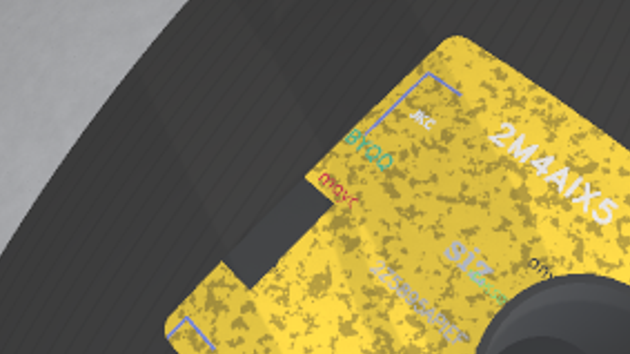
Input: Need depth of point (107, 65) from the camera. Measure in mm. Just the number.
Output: 1520
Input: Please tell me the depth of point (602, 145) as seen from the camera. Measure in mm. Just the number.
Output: 279
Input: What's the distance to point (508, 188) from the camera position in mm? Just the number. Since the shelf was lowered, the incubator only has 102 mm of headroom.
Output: 283
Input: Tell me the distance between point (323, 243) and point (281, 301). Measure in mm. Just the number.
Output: 36
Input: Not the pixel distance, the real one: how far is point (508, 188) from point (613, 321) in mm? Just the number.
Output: 113
